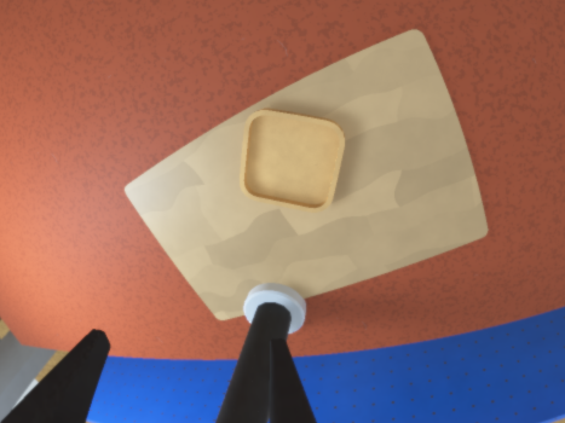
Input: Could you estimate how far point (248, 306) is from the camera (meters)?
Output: 0.449
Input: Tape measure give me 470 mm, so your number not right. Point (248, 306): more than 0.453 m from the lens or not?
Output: Yes.
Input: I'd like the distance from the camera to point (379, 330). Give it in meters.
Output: 0.477
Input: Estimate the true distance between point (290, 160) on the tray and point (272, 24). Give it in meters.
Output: 0.159
